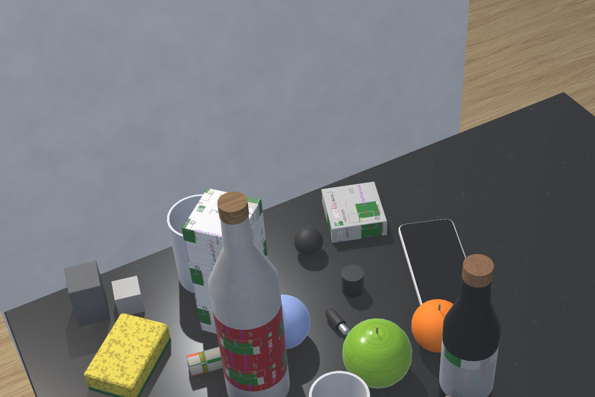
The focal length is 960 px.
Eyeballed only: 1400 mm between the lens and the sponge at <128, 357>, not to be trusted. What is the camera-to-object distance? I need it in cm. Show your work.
Actual size ≈ 7.2 cm
Endpoints: (102, 342), (153, 370)
Apparent size = √((153 - 102)² + (370 - 342)²) = 58 px
Depth = focal length · actual size / apparent size = 960 · 7.2 / 58 = 119.2 cm
